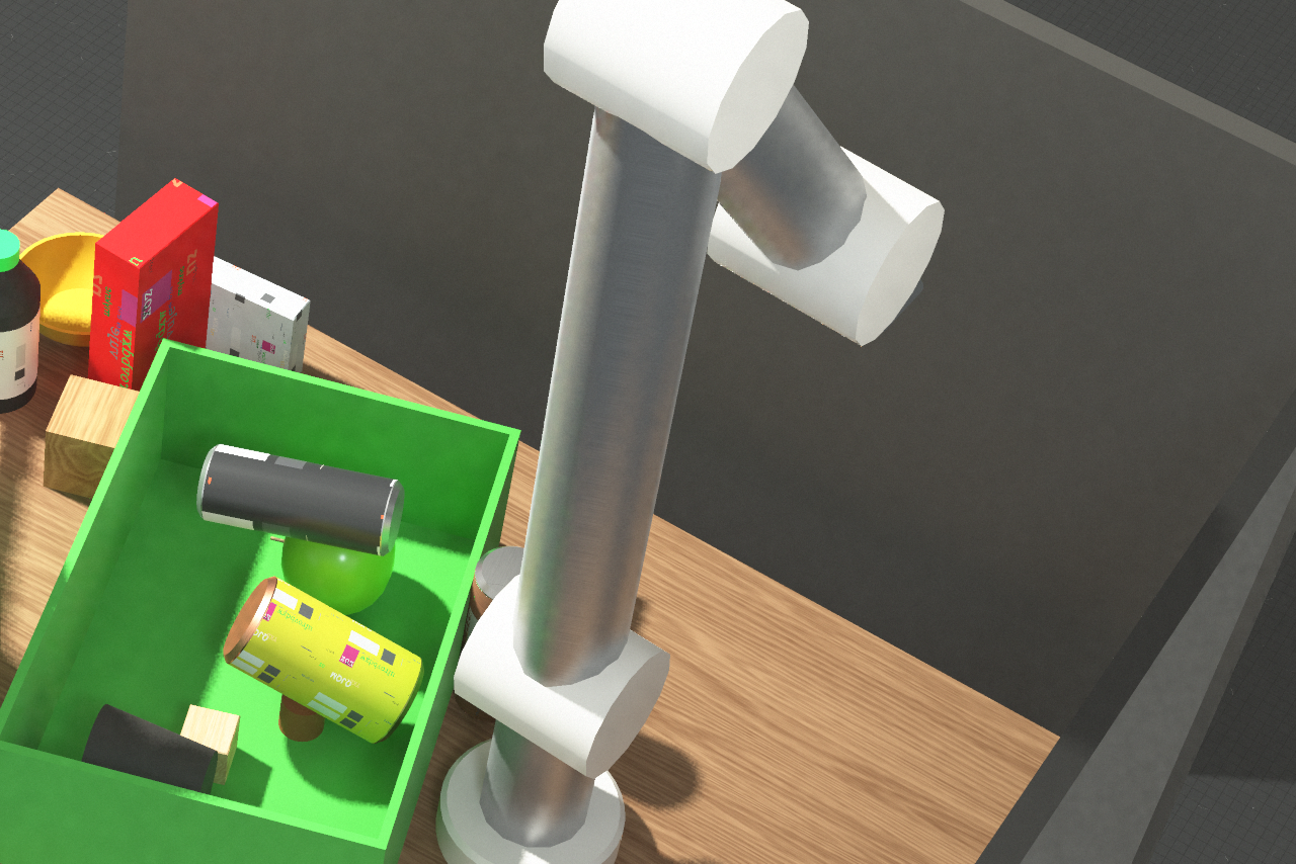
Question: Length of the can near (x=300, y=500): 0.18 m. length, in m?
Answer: 0.18 m.

